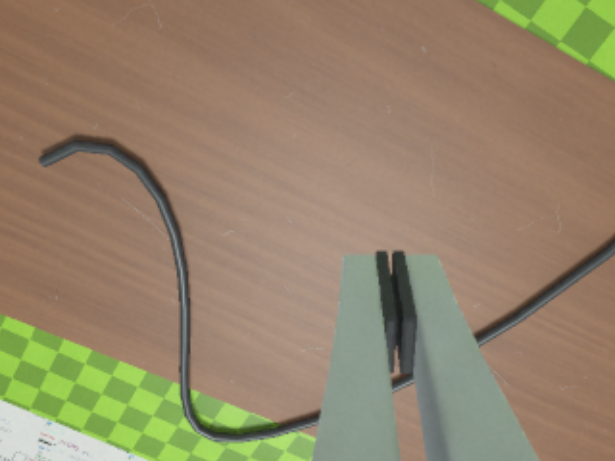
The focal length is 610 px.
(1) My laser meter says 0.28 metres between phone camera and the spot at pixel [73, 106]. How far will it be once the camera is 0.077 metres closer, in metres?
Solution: 0.203 metres
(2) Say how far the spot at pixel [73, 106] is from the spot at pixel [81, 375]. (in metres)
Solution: 0.159 metres
